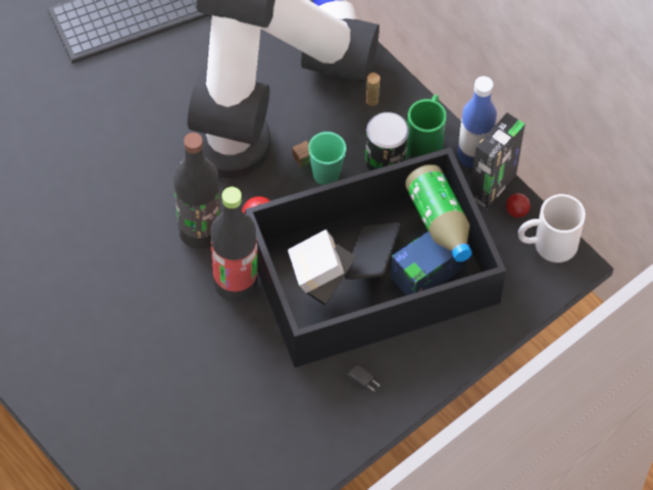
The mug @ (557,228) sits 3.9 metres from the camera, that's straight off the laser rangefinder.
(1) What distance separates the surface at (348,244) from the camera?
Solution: 3.88 metres
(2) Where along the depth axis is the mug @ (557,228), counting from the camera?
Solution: 3.9 metres
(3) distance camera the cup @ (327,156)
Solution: 3.94 metres
